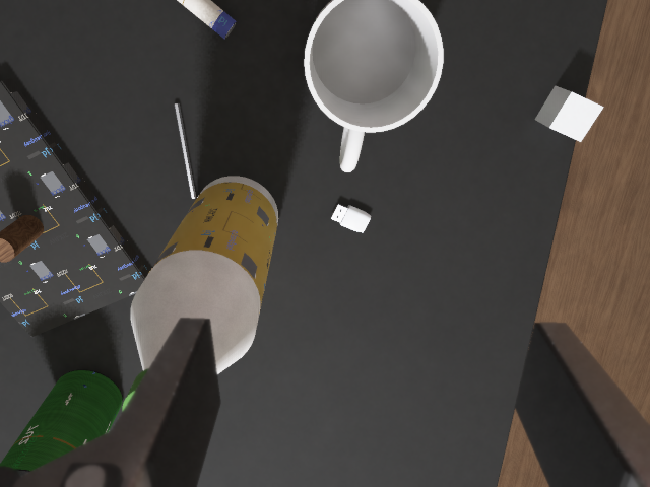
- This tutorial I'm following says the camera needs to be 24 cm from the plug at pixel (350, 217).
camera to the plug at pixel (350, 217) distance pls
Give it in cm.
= 39.9
